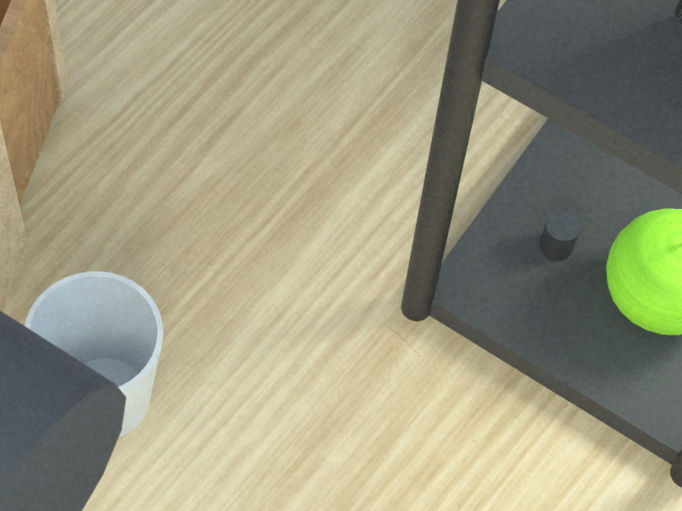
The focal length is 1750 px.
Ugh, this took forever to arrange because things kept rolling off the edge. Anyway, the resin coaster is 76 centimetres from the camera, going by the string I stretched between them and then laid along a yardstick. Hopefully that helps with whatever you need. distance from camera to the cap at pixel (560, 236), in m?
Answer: Around 0.984 m
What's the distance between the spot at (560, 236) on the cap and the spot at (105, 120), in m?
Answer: Around 0.284 m
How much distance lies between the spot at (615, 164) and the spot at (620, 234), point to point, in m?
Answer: Around 0.082 m
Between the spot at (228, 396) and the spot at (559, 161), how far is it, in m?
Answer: Around 0.241 m
